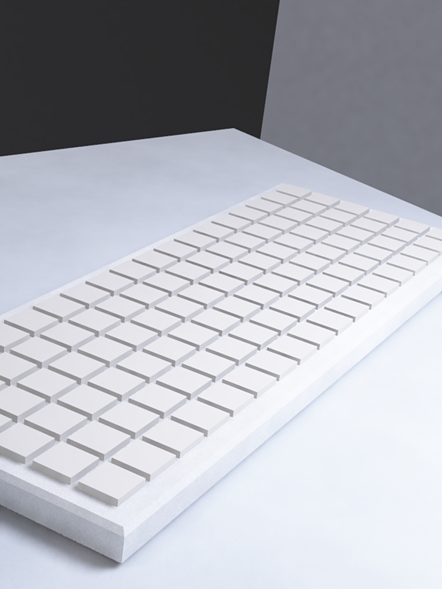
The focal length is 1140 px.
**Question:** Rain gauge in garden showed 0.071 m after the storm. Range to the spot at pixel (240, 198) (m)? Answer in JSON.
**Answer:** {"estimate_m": 0.707}

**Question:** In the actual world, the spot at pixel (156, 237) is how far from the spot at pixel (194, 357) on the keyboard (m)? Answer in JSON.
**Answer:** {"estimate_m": 0.176}

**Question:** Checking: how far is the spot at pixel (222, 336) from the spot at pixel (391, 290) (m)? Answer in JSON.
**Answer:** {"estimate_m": 0.106}

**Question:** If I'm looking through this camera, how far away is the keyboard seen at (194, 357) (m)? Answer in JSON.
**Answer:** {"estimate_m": 0.466}

